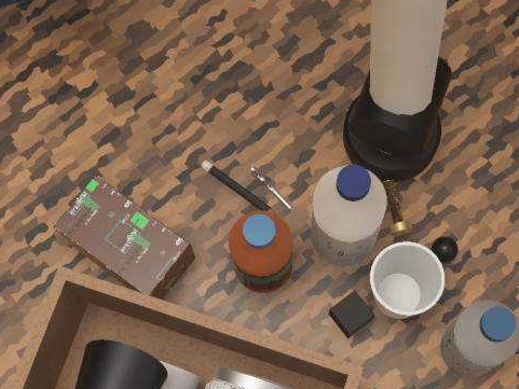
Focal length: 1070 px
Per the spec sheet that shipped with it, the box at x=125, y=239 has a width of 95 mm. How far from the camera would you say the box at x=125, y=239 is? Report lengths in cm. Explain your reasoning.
Physical span = 9.5 cm (given)
Opposite edges: (103, 269), (146, 212)
Apparent span = sqrt((146 - 103)**2 + (269 - 212)**2) = 71 px
Depth = focal length * physical span / apparent span = 1070 * 9.5 / 71 = 143.2 cm
